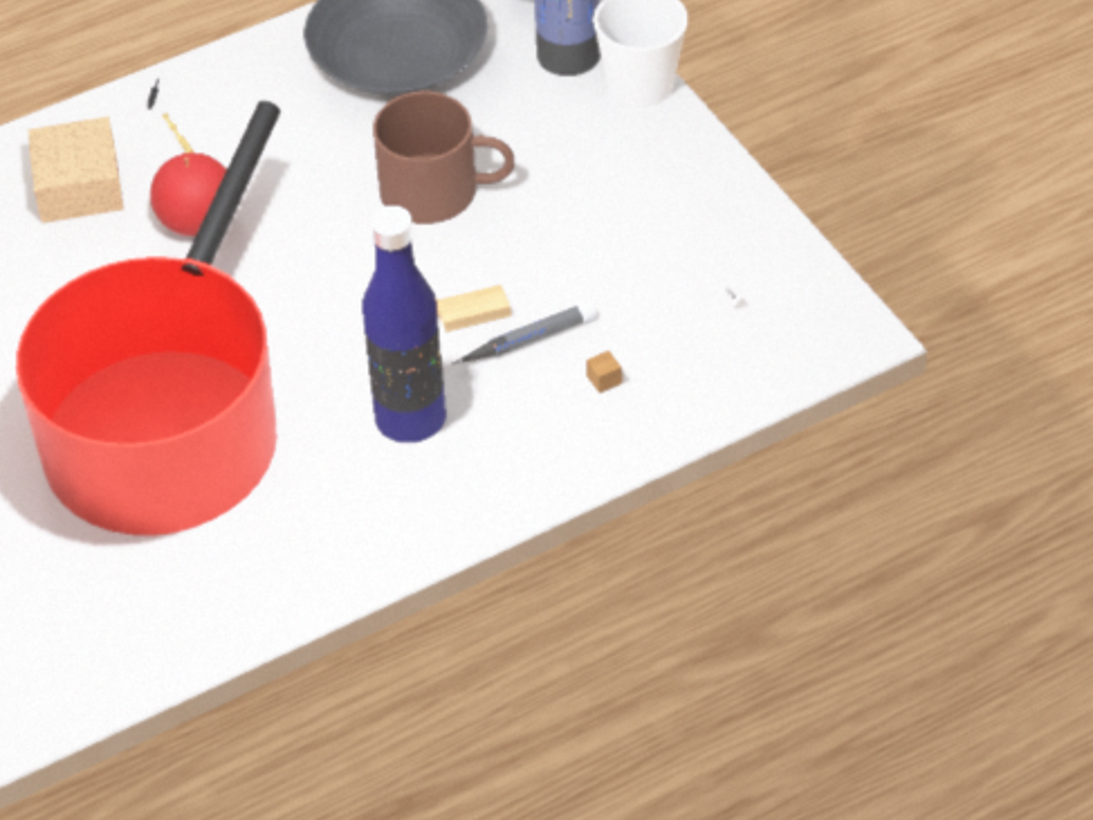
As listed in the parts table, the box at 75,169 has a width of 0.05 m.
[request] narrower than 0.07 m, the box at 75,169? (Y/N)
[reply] Y
